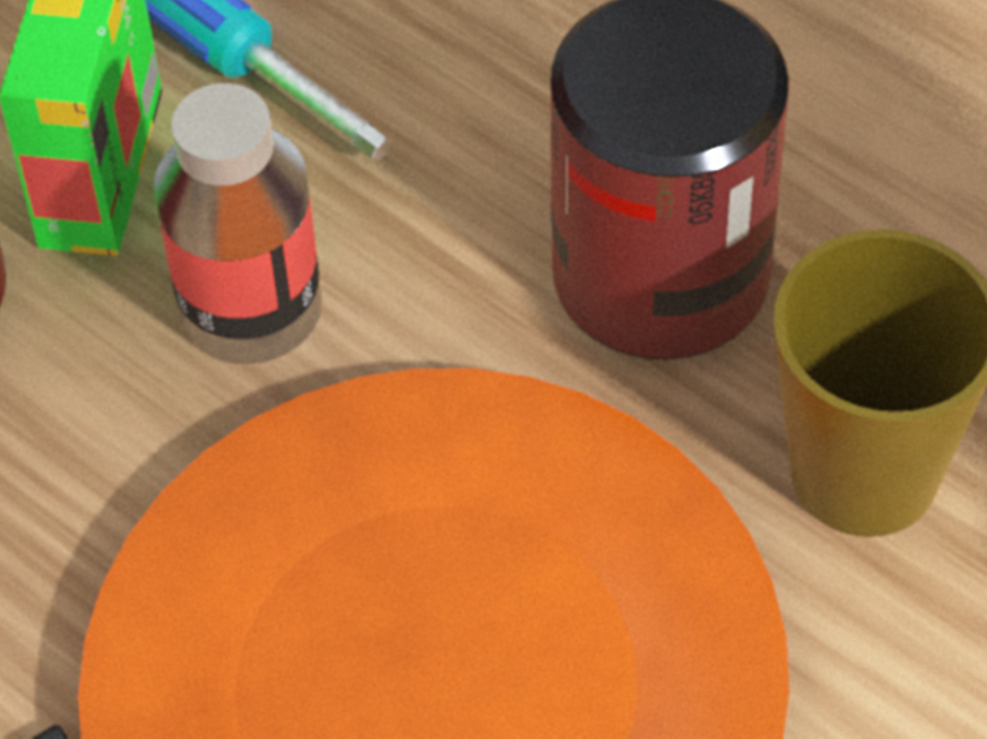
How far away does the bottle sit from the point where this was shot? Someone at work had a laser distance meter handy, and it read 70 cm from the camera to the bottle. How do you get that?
Distance ≈ 70.0 cm (from the question)
No estimate is needed, so the answer is 70.0 cm.
